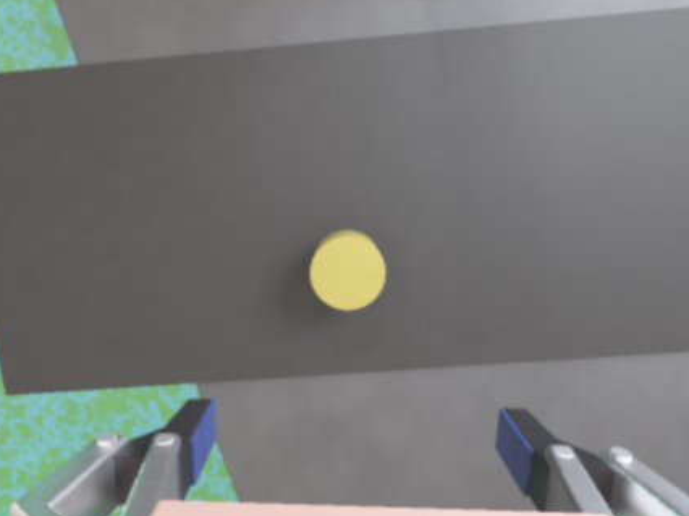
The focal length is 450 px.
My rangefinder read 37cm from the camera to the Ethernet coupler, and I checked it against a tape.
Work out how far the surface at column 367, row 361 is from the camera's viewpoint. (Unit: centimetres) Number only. 37.8
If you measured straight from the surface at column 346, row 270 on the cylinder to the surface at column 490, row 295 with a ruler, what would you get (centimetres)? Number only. 12.9
